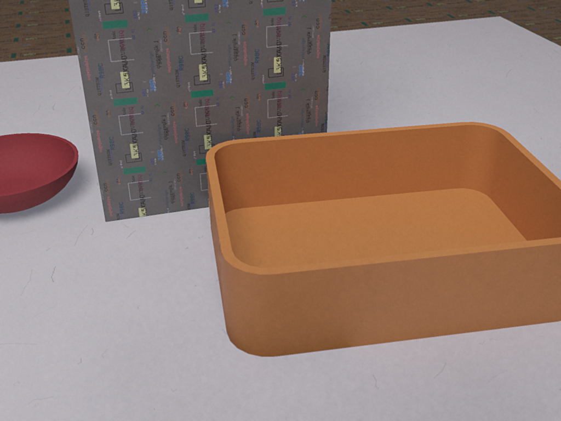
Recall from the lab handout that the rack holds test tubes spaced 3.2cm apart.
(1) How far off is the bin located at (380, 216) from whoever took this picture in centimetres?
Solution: 49.9cm
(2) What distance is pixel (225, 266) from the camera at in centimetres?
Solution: 36.3cm
